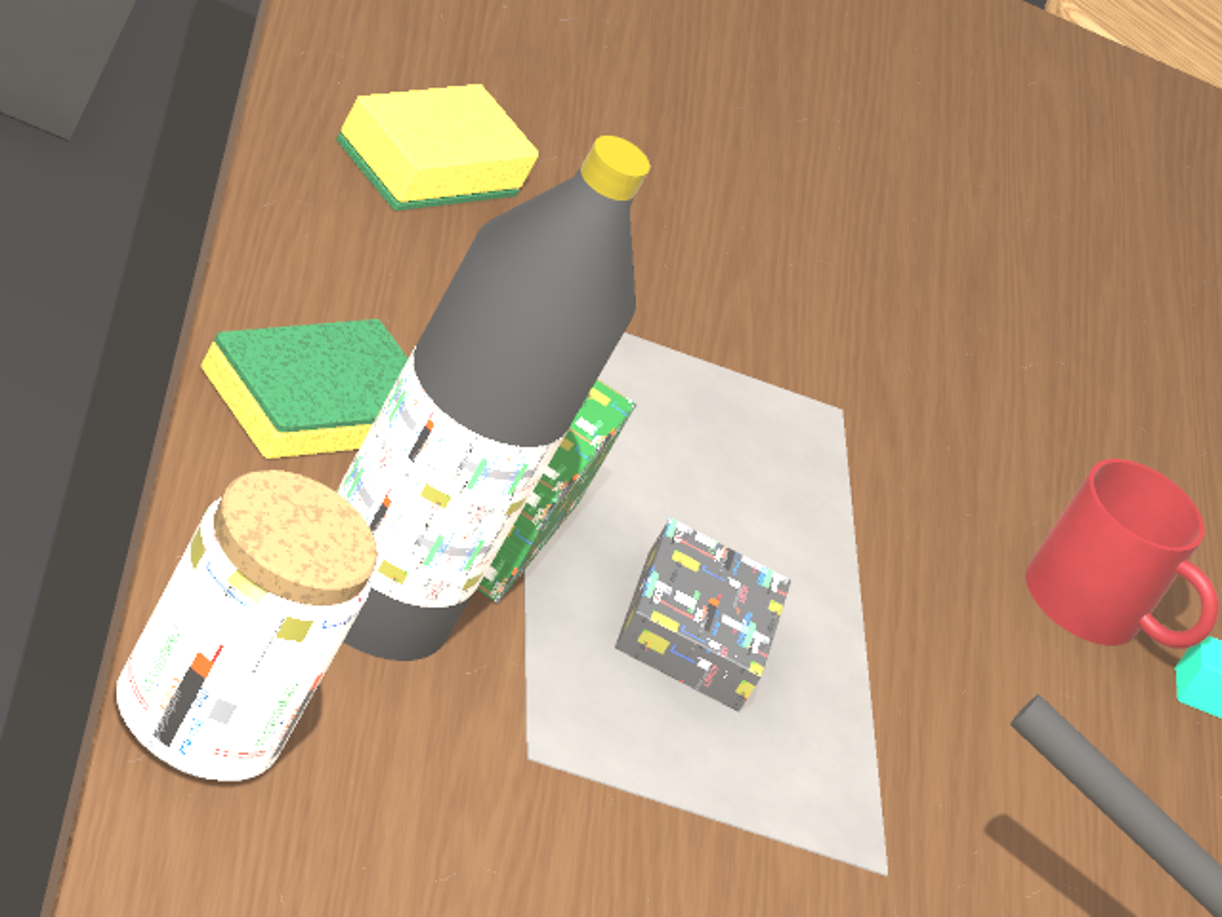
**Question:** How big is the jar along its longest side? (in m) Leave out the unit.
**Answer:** 0.16

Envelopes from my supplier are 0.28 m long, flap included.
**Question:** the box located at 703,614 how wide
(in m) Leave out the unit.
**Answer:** 0.08

